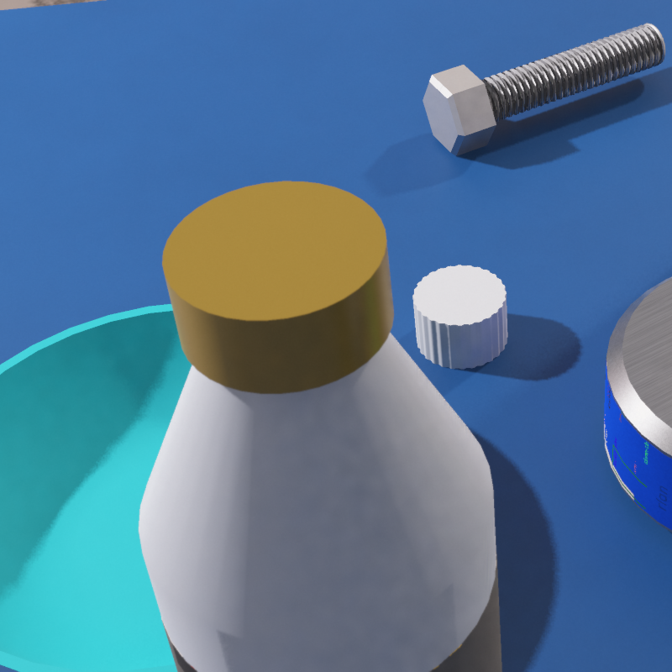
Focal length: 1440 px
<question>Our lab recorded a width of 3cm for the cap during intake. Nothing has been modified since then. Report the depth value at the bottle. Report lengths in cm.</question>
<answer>Approx. 22.7 cm.</answer>
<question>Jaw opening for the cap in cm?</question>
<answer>3 cm.</answer>
